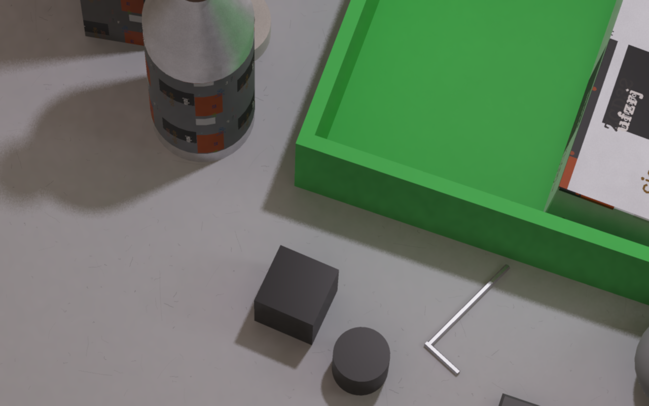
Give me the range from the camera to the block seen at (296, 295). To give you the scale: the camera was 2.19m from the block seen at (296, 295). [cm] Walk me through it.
Depth = 219.0 cm (as stated)
There's nothing to calculate: the depth is 219.0 cm.
